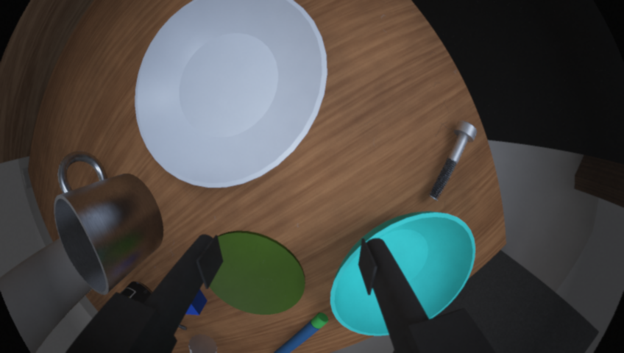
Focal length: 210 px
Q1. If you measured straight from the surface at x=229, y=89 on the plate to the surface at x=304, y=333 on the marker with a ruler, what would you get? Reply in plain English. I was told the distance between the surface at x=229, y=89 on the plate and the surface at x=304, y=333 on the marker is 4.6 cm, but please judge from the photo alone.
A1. It's about 23.5 cm.

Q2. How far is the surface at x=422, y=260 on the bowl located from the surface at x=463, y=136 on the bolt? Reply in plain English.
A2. My estimate is 11.5 cm.

